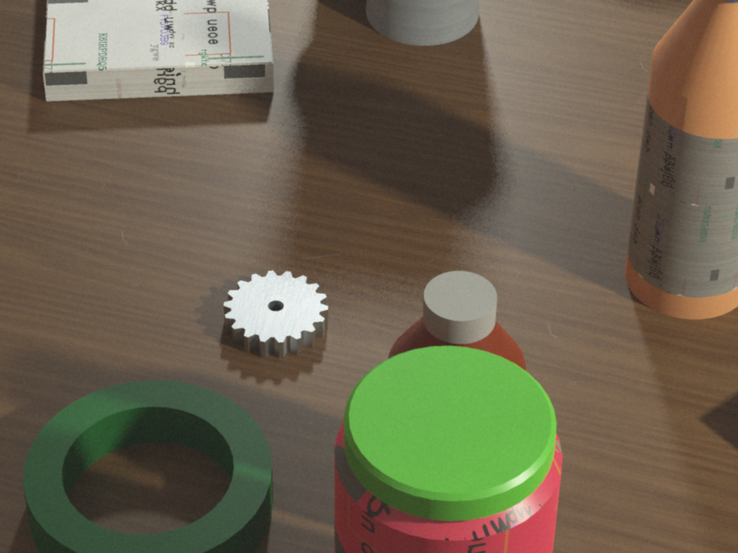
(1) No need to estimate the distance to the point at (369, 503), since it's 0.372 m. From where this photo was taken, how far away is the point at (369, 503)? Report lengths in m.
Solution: 0.372 m
